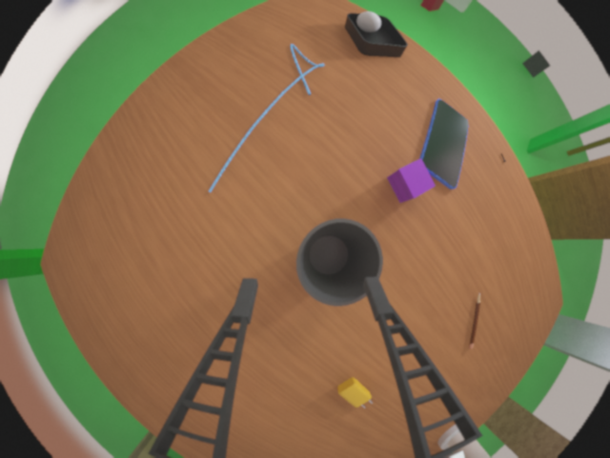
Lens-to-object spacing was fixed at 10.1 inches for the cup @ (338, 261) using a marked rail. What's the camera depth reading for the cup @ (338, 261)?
10.1 inches
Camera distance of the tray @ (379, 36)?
about 10.8 inches
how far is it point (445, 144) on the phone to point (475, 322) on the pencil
about 11.9 inches
